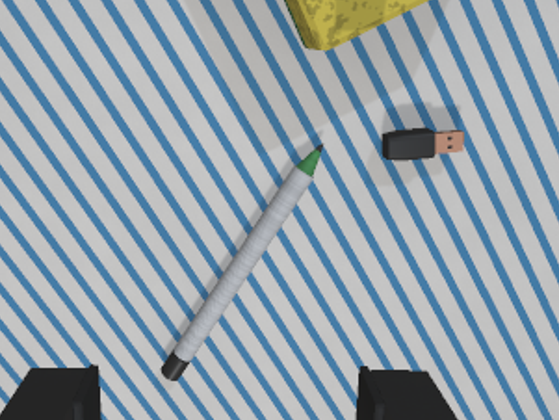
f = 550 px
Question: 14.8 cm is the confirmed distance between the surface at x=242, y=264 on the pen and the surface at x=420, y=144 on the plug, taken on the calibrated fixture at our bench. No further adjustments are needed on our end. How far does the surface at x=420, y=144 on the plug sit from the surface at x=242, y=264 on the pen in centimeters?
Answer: A straight line from the surface at x=242, y=264 on the pen to the surface at x=420, y=144 on the plug would be 14.8 cm long.

